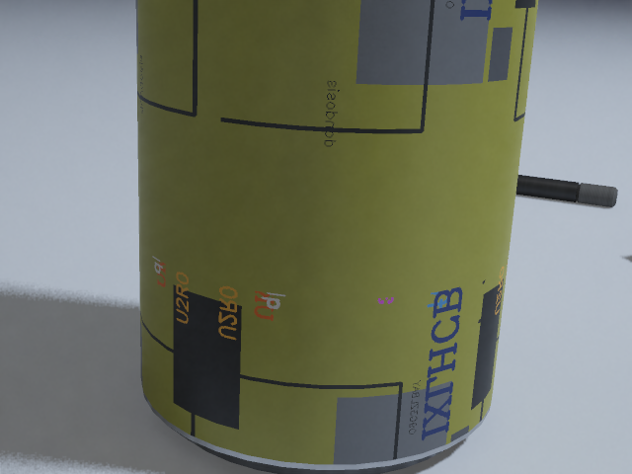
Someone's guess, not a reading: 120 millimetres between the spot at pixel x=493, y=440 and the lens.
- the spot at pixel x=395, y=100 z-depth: 122 millimetres
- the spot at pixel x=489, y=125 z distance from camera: 132 millimetres
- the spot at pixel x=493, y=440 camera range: 157 millimetres
